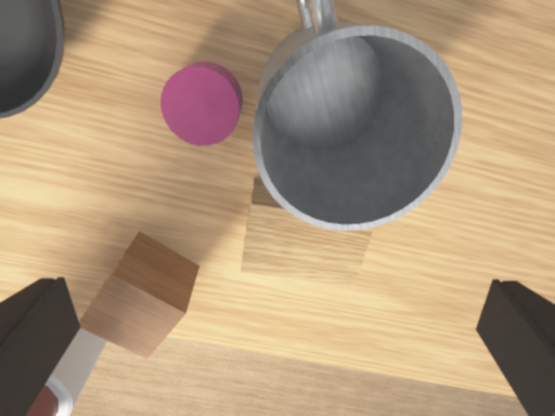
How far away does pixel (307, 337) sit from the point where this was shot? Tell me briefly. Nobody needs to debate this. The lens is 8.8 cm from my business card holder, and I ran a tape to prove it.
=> The range from the camera to pixel (307, 337) is 33.7 cm.
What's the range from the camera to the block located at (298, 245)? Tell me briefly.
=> The depth of the block located at (298, 245) is 24.2 cm.
